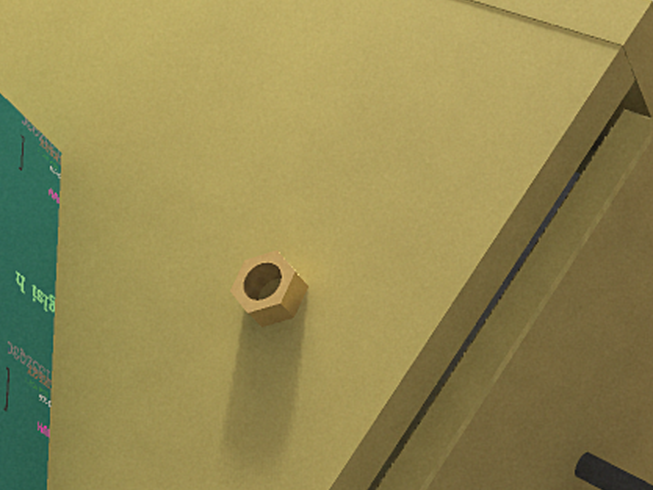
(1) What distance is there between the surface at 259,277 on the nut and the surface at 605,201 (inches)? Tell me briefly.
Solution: Roughly 3.6 inches in a straight line.
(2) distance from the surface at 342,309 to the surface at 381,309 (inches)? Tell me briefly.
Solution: Estimated: 0.4 inches.
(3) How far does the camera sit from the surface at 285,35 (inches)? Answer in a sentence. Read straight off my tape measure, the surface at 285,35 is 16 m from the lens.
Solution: Roughly 16 inches. The 16 m figure must have the wrong number or unit.
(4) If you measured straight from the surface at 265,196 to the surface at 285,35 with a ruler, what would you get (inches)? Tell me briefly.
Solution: About 2.2 inches, straight-line.
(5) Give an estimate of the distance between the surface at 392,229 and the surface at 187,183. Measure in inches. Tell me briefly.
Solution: Just about 2.7 inches.
